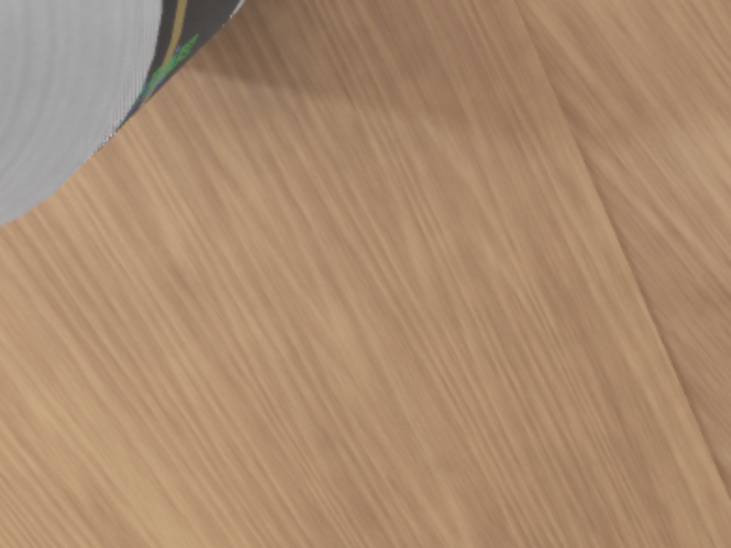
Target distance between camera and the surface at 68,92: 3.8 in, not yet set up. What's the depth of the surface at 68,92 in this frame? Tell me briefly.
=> About 4.5 in.
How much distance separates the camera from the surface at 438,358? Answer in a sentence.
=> Its depth is about 10.3 in.
